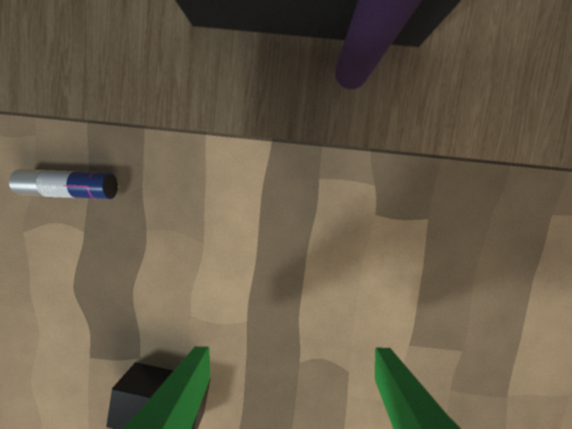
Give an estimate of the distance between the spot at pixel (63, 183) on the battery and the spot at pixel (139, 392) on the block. around 11.6cm
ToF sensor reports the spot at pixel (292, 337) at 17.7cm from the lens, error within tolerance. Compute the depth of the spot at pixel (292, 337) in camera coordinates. 17.7cm
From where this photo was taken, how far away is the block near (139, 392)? around 16cm
